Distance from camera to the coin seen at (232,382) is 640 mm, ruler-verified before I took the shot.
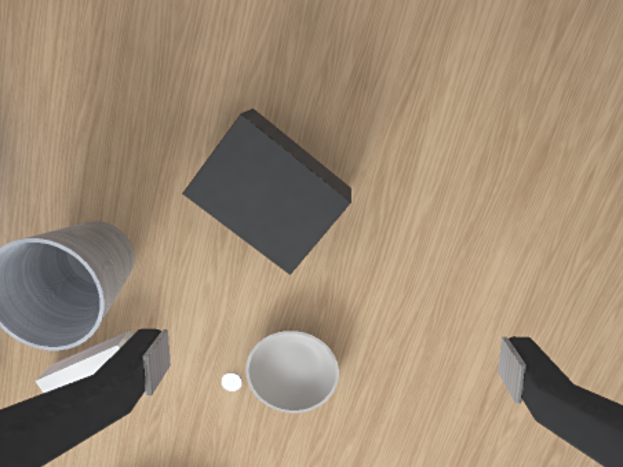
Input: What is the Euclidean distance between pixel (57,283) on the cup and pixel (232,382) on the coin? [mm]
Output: 217 mm
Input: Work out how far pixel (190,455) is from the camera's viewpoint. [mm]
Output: 675 mm
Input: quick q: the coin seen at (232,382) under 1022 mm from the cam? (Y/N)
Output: Y
